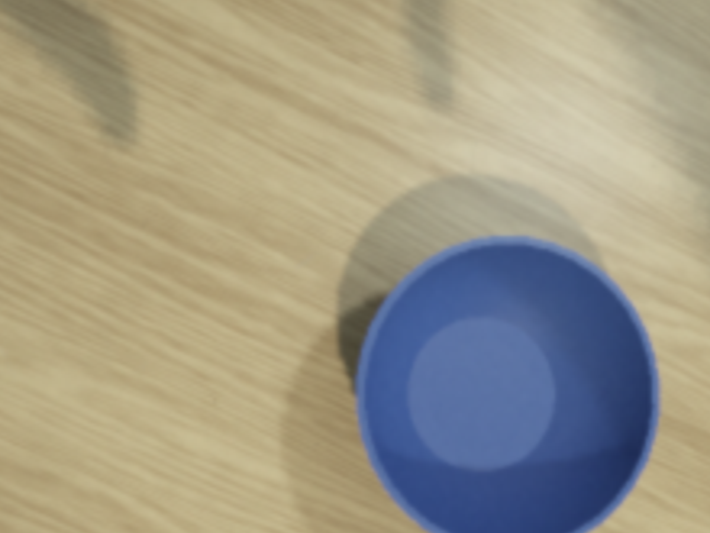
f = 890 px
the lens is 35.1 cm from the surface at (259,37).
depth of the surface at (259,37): 35.1 cm.
